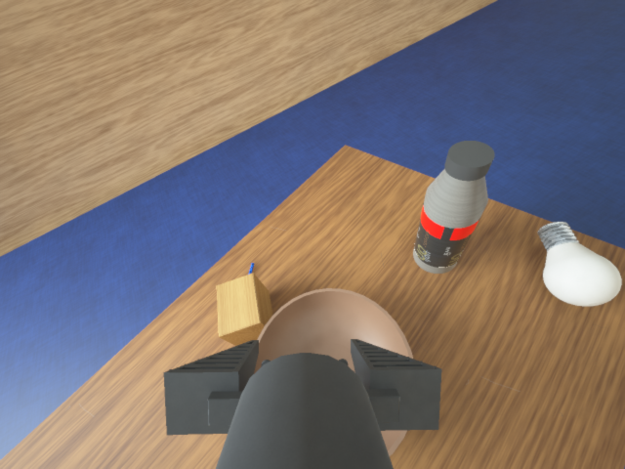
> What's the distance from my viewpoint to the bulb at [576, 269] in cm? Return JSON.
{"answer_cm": 22.6}
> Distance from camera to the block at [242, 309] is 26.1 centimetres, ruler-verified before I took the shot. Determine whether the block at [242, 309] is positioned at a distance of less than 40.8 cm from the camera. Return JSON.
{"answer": true}
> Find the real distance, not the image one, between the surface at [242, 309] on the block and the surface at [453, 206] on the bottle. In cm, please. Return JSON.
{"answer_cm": 21.4}
